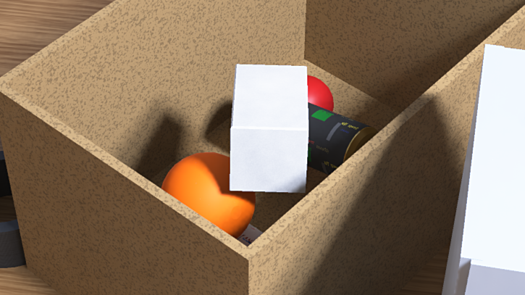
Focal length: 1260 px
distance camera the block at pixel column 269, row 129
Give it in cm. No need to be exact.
92
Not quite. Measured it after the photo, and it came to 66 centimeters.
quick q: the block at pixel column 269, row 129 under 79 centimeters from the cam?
yes
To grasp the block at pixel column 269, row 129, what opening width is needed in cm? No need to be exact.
4
